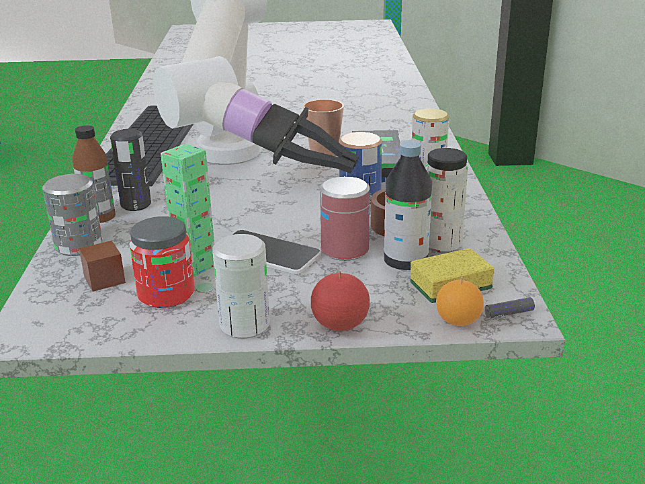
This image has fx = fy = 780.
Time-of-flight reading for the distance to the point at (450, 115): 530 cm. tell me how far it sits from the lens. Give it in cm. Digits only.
530

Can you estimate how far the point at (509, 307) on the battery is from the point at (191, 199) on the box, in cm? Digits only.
61.3

